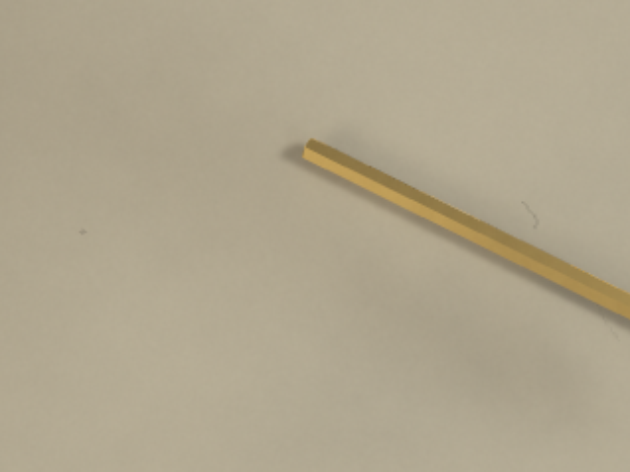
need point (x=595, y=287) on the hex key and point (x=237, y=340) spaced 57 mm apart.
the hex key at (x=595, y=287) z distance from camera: 140 mm
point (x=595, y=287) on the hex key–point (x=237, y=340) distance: 53 mm
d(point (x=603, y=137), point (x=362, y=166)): 40 mm
